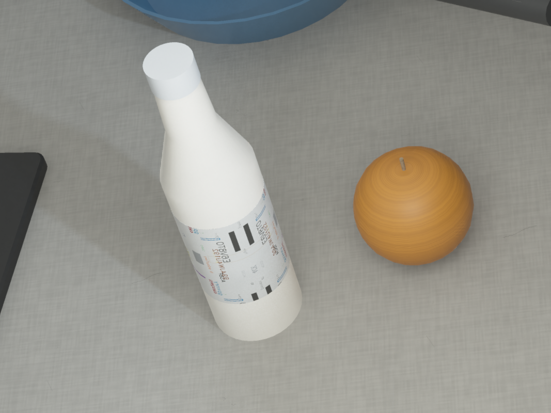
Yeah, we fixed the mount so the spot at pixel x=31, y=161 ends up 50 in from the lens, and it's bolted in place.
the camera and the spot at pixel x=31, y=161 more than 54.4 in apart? no
